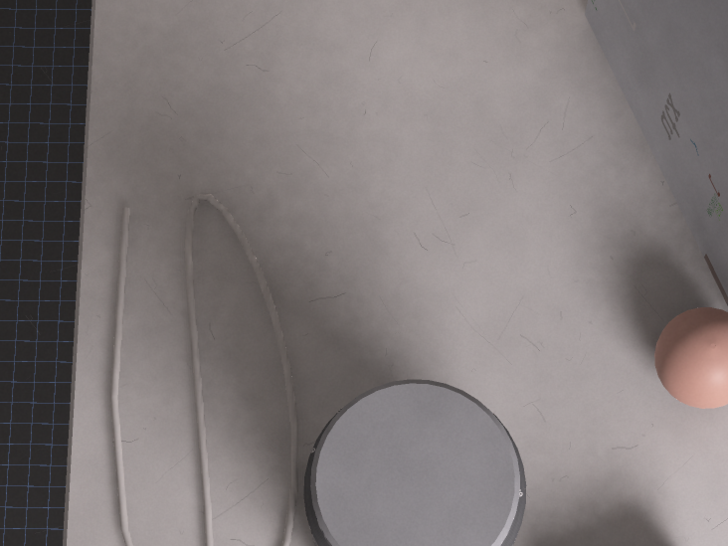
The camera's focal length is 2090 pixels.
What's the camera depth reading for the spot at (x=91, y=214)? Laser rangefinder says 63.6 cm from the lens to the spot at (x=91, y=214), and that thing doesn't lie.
63.6 cm
